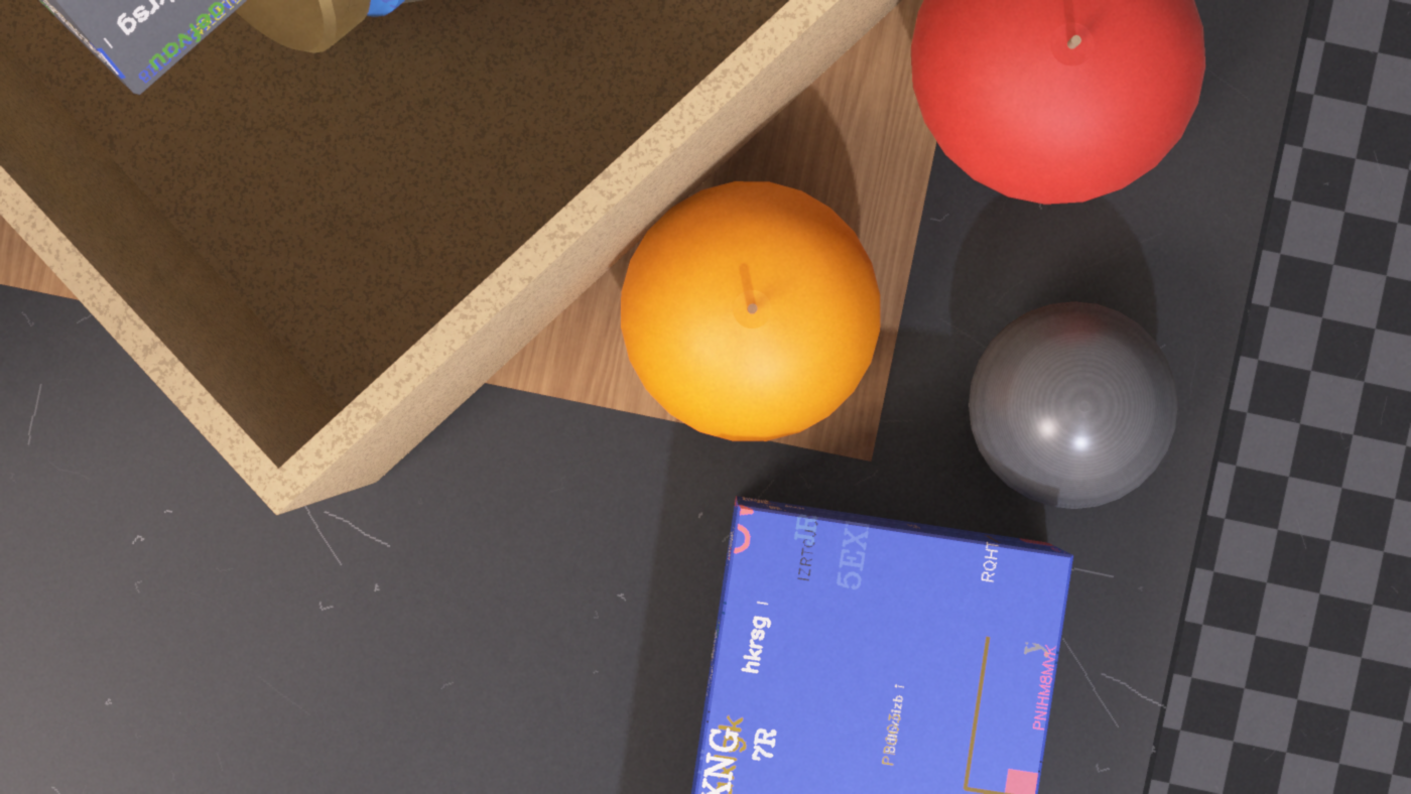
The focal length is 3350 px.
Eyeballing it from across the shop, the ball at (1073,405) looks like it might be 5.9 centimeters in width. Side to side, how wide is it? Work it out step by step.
Distance ≈ 90.5 cm
Opposite edges: (1000, 332), (1146, 478)
Apparent size = √((1146 − 1000)² + (478 − 332)²) = 206 px
Real size = distance × apparent size / focal length = 90.5 × 206 / 3350 = 5.6 cm
